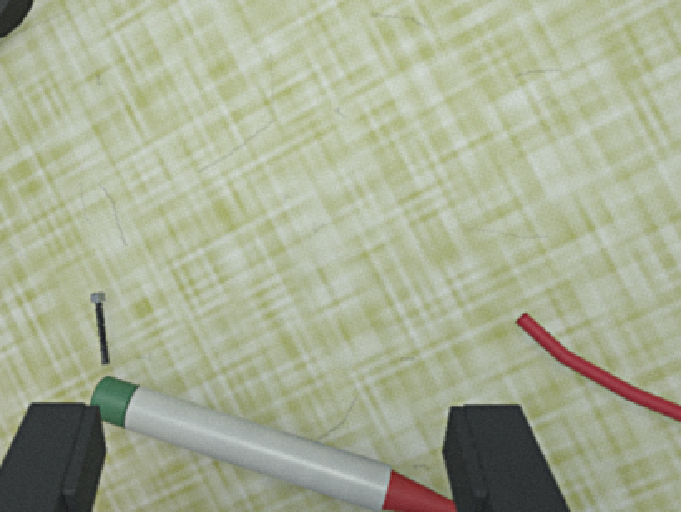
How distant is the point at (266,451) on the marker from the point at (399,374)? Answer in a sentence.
It comes to 49 mm.

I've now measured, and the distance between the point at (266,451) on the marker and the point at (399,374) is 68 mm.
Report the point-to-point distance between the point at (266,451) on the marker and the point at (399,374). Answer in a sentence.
It's 68 mm, as stated.

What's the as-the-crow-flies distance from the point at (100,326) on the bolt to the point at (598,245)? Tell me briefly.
Straight line: 227 mm.

